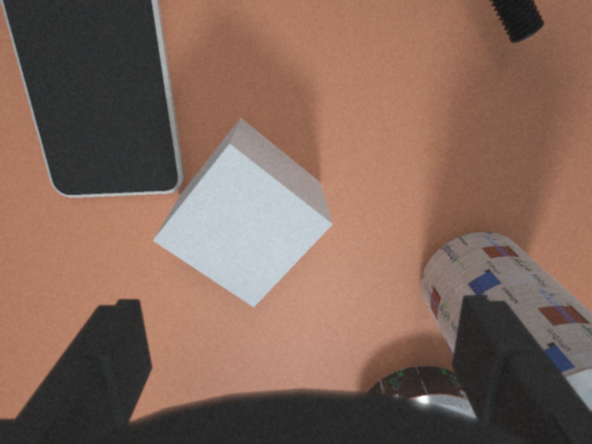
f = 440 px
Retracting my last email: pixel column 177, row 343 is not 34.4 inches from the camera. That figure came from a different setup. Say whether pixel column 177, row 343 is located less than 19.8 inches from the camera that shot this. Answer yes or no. Yes
